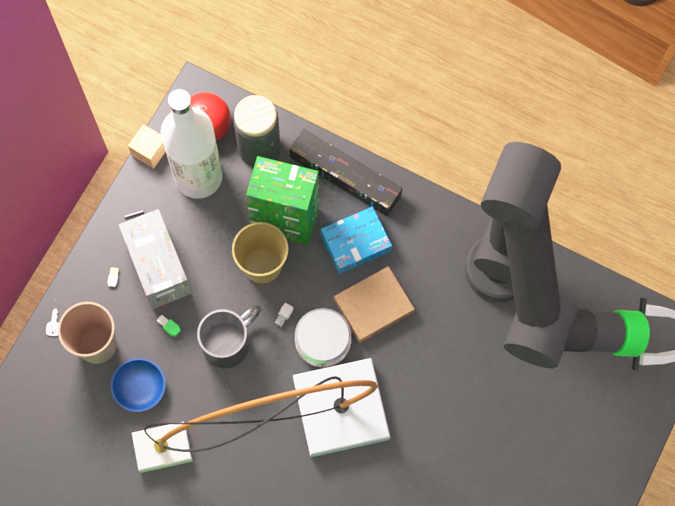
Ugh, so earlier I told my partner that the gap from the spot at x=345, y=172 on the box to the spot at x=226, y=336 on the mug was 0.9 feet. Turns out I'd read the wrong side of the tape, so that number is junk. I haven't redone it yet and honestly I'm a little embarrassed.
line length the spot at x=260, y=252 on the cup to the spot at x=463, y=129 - 3.4 feet
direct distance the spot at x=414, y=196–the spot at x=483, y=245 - 0.7 feet
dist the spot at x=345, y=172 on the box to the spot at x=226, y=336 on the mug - 1 foot
